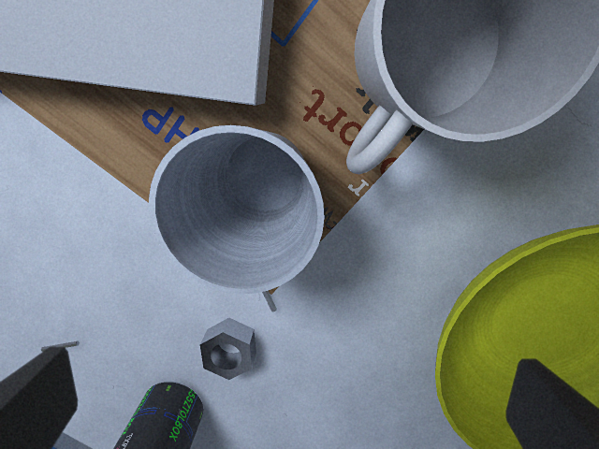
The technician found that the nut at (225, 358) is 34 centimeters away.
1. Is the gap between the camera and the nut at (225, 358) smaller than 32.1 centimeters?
No
